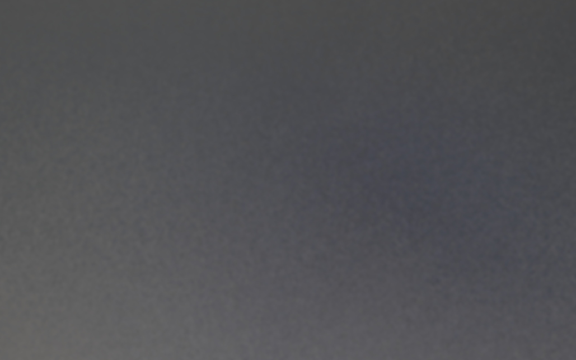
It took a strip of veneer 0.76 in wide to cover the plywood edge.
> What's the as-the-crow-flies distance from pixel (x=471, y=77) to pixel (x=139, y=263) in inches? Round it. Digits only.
3
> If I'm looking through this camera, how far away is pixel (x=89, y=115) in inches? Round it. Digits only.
6
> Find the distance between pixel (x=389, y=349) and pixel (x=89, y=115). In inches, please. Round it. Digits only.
3
